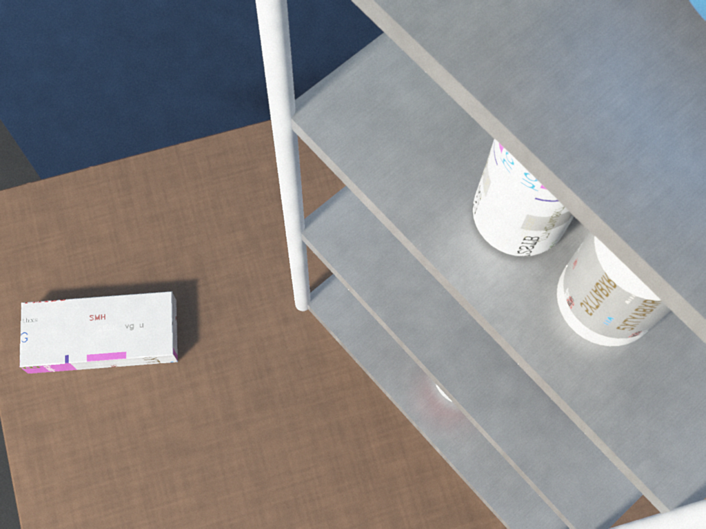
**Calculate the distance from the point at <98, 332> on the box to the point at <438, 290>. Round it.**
34 centimetres

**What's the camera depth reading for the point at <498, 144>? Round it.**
46 centimetres

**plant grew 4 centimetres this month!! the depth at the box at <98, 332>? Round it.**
88 centimetres

